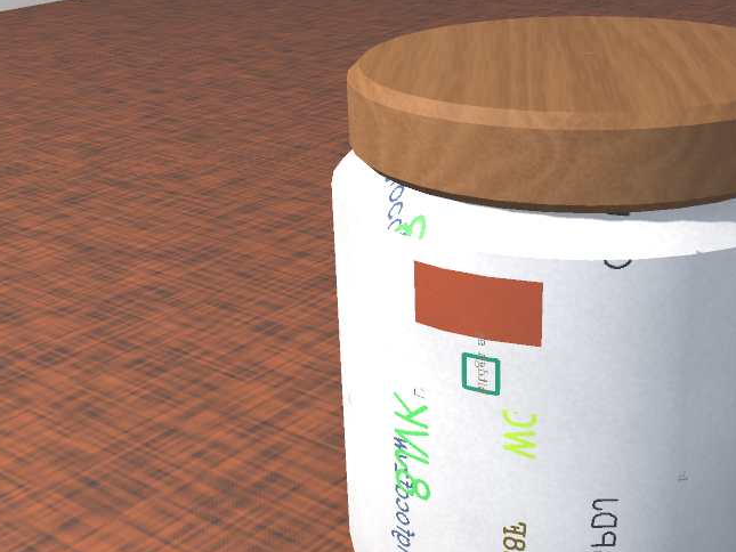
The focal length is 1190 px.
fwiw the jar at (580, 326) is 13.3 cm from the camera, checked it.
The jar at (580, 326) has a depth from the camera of 13.3 cm.
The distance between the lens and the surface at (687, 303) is 13.2 cm.
